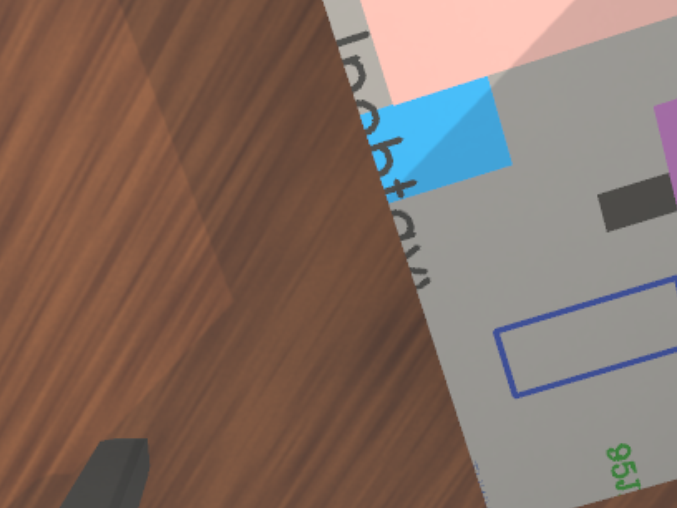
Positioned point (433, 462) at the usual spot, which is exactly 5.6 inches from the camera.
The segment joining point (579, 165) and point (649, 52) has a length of 0.5 inches.
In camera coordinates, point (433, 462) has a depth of 5.6 inches.
